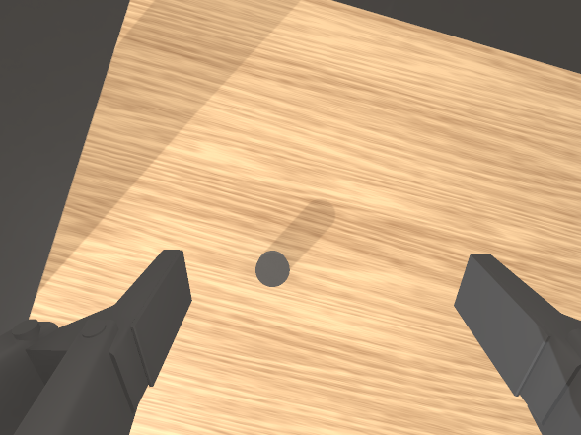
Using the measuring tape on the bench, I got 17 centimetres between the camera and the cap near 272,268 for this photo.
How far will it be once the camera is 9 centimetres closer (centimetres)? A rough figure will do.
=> 8 centimetres.
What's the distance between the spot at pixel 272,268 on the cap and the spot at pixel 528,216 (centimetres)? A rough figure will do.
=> Around 18 centimetres.
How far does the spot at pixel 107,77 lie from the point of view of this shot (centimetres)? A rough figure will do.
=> Around 19 centimetres.
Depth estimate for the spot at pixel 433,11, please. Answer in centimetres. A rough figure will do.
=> Around 78 centimetres.
